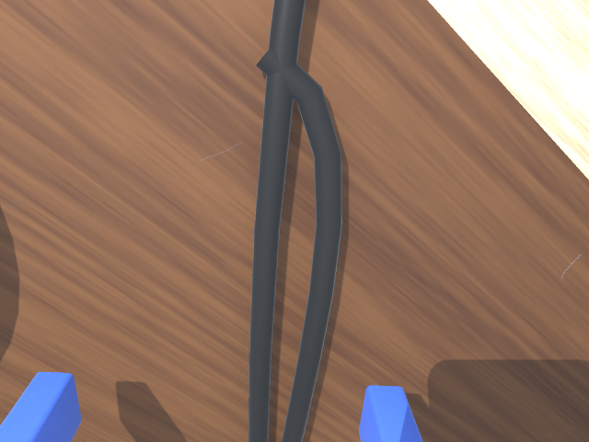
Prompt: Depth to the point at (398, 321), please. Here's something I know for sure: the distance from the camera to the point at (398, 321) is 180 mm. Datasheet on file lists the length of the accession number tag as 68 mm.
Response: 180 mm

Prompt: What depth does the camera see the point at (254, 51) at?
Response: 135 mm

